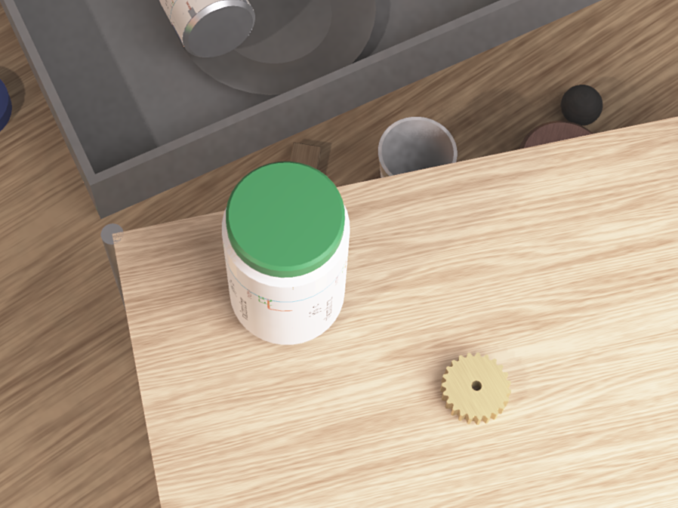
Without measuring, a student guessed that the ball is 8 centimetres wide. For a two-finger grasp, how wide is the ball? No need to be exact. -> 4 centimetres.
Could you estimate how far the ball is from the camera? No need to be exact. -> 131 centimetres.
